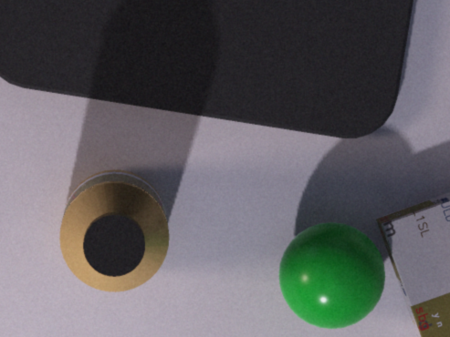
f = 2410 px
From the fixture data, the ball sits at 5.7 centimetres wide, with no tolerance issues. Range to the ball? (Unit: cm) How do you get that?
Actual size: about 5.7 cm (as stated)
Endpoints: (294, 238), (369, 313)
Size in pixels = sqrt((369 - 294)^2 + (313 - 238)^2) = 106 px
Depth = focal length * actual size / size in pixels = 2410 * 5.7 / 106 = 129.6 cm
